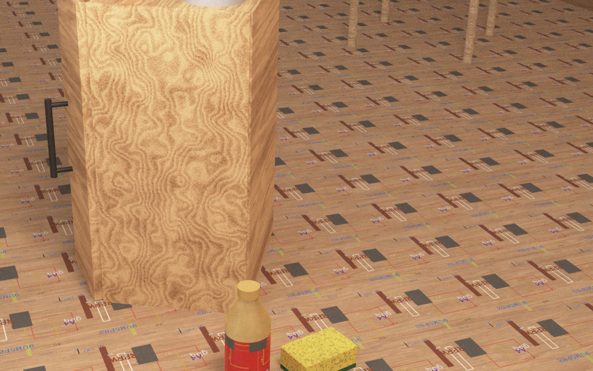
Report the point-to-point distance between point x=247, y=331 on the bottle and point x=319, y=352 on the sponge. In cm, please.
14.6 cm
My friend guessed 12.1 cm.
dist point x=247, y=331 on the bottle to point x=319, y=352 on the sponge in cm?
14.6 cm
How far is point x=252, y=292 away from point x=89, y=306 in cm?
38.1 cm
